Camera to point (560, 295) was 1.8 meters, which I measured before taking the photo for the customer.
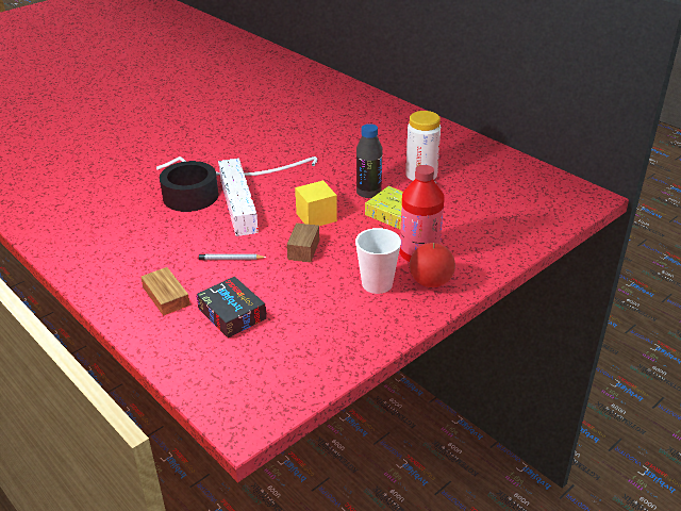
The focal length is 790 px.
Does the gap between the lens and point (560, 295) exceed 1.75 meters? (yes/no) Yes.
